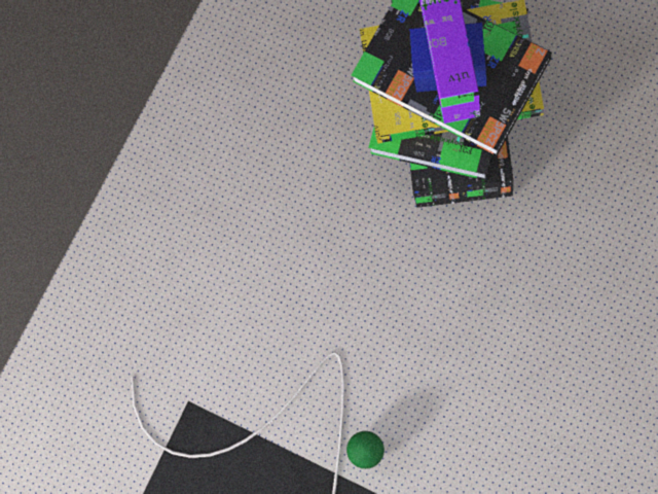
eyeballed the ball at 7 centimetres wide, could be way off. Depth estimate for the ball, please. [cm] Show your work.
Physical size ≈ 4.1 cm
Edge pixels: (352, 436), (378, 462)
Size in pixels = √((378 - 352)² + (462 - 436)²) = 37 px
Focal length ≈ 1400 px
Depth = focal length × physical size / size in pixels = 1400 × 4.1 / 37 = 155.1 cm
